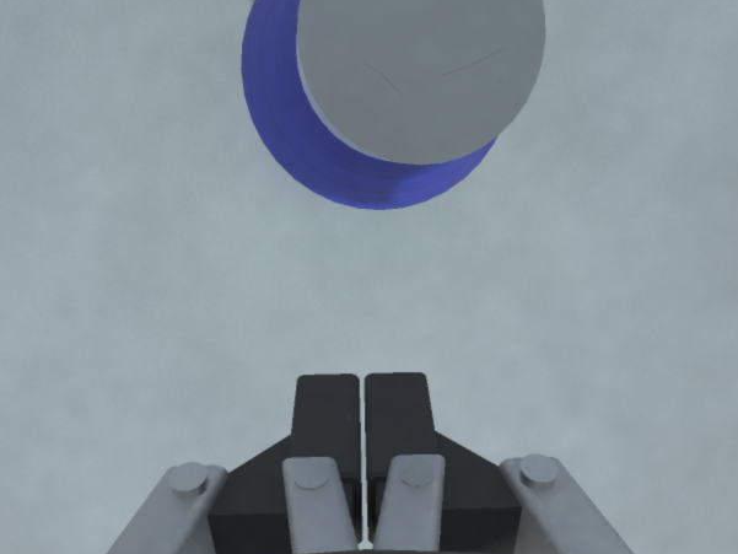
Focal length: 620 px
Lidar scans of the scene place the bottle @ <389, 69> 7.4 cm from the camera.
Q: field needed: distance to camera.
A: 7.4 cm
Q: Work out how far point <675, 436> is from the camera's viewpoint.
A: 22.7 cm
